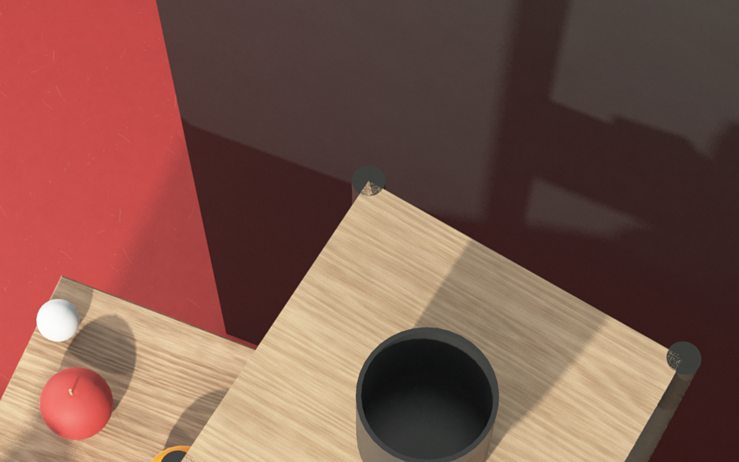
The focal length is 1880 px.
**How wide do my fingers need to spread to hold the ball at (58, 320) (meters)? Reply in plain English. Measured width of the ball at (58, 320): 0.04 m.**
The width of the ball at (58, 320) is 0.04 m.

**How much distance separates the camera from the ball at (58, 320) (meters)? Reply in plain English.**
The depth at the ball at (58, 320) is 1.8 m.

